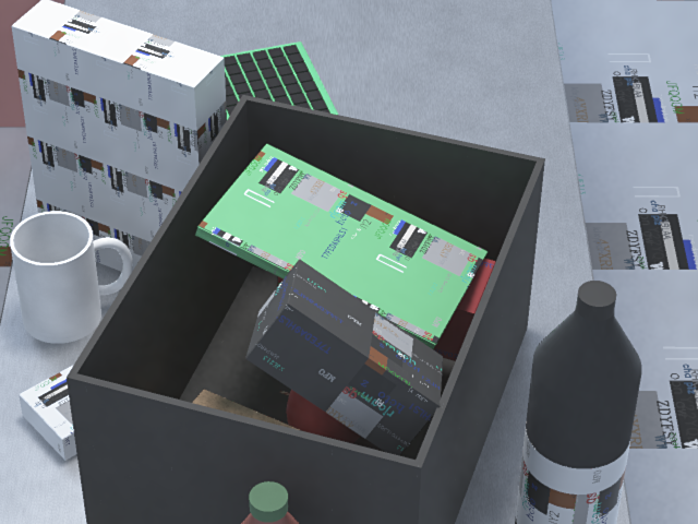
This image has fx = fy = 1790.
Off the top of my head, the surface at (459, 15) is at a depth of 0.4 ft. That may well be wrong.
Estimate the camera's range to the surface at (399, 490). ~4.6 ft.
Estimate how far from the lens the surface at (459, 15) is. ~7.3 ft.
